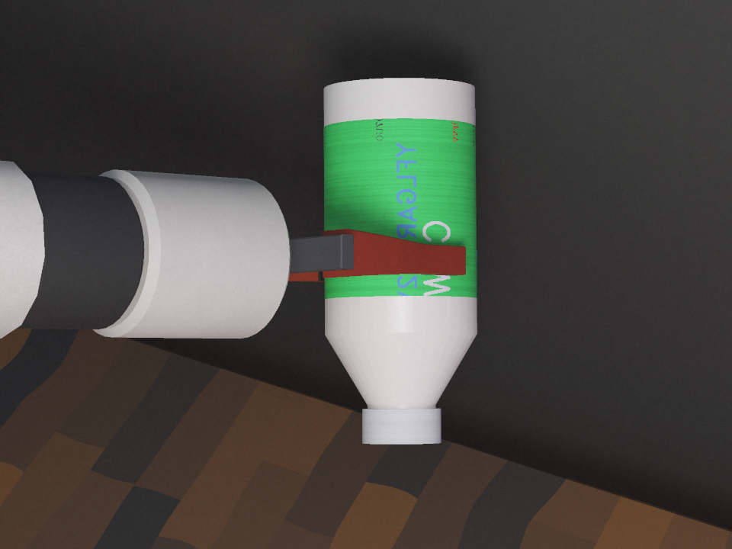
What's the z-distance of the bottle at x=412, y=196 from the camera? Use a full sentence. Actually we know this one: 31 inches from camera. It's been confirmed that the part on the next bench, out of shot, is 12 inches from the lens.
Relative to the camera, the bottle at x=412, y=196 sits at a depth of 31 inches.

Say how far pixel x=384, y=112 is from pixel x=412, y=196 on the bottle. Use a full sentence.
A string stretched from pixel x=412, y=196 on the bottle to pixel x=384, y=112 would measure 1.3 inches.

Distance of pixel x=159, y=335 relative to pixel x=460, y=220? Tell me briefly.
The 3D distance between pixel x=460, y=220 and pixel x=159, y=335 comes to 5.1 inches.

